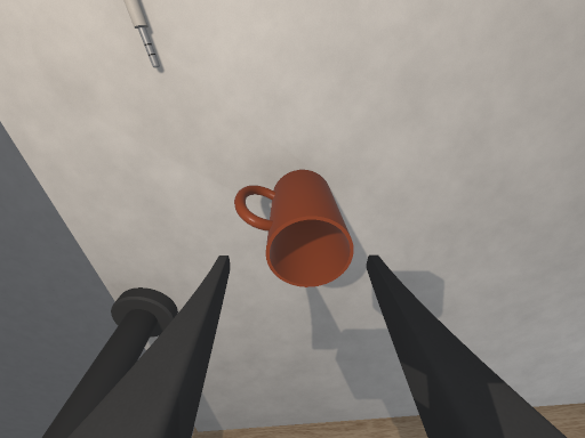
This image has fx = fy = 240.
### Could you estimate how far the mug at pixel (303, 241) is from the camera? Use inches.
10.7

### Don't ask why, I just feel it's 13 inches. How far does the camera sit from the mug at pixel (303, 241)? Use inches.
10.7

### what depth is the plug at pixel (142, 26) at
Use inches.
8.1

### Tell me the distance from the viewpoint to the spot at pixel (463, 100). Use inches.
9.8

